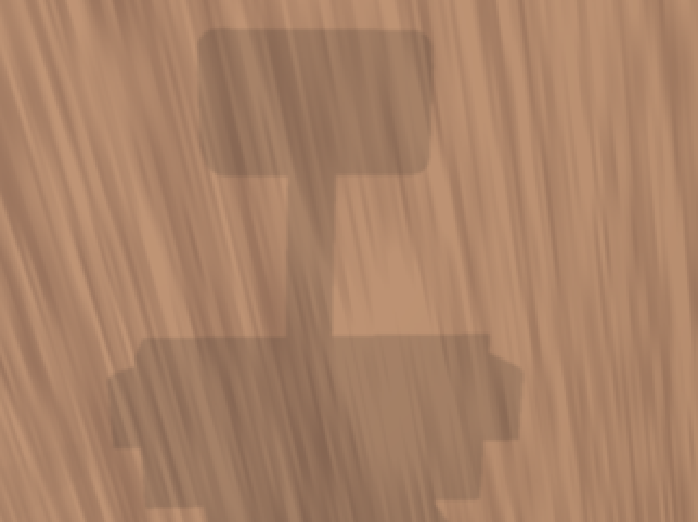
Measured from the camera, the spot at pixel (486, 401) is 30.1 cm away.
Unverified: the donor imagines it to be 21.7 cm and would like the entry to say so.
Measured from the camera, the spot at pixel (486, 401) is 30.1 cm away.
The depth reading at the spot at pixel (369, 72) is 26.7 cm.
